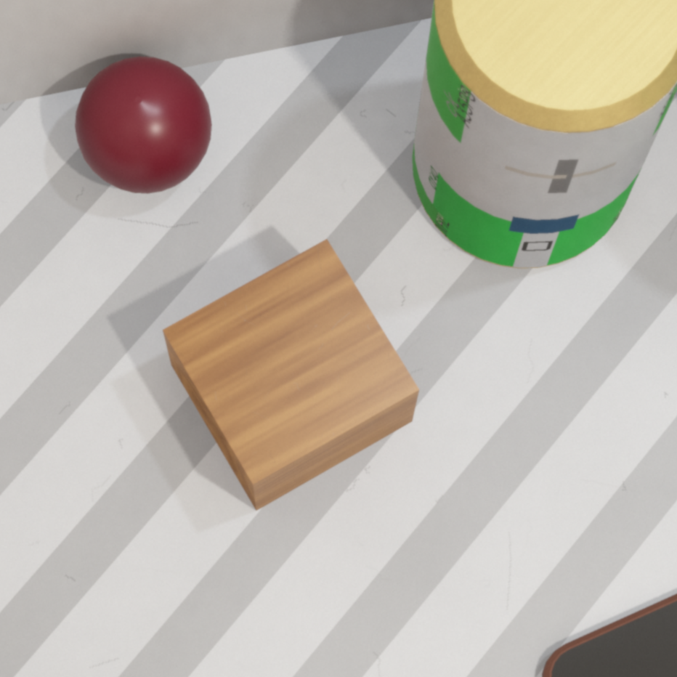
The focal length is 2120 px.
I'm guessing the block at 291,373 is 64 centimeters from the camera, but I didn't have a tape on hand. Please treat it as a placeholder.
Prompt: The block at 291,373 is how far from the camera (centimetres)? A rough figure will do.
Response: ~58 centimeters

